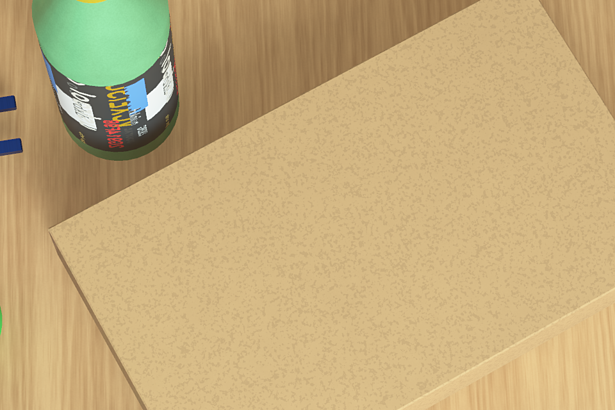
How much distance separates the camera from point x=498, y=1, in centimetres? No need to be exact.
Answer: 96 cm
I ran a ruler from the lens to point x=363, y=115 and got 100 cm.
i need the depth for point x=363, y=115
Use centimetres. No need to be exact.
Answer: 100 cm
